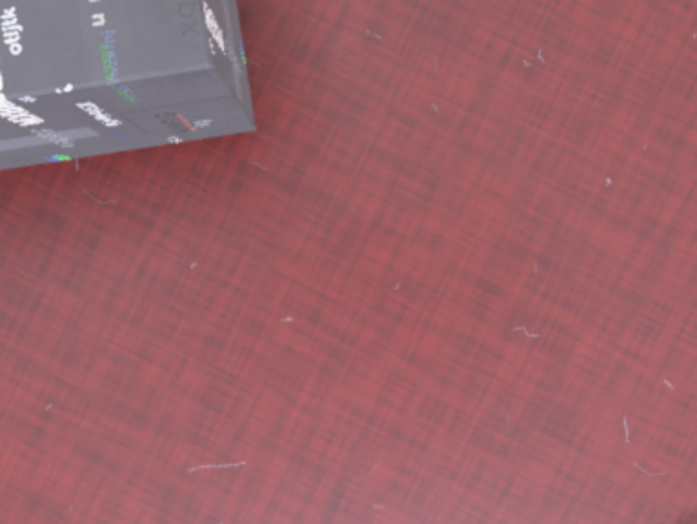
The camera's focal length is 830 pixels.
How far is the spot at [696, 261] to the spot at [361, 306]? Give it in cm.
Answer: 9.2
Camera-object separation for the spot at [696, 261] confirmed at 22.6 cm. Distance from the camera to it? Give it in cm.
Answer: 22.6
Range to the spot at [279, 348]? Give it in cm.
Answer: 22.8
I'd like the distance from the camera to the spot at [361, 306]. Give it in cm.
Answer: 22.8
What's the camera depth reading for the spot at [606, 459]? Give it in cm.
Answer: 22.4
